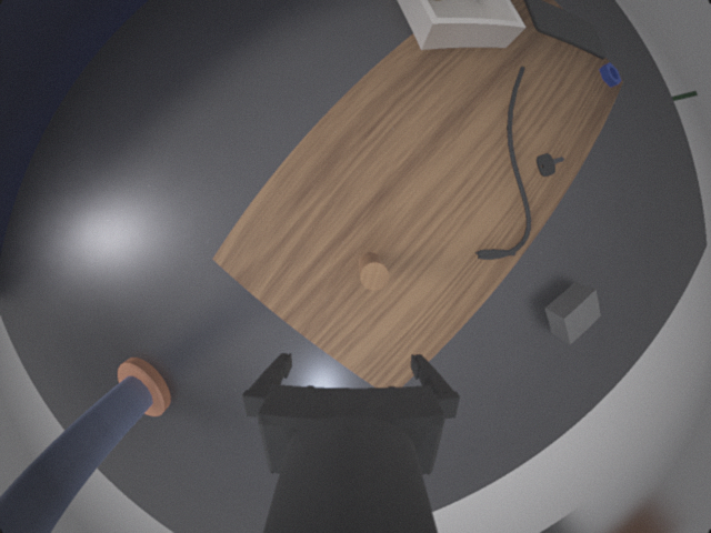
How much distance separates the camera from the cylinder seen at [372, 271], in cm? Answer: 20.1
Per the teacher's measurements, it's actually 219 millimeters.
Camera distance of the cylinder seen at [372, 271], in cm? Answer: 21.9
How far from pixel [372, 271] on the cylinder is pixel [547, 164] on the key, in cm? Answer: 25.4
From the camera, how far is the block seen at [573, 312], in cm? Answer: 25.4
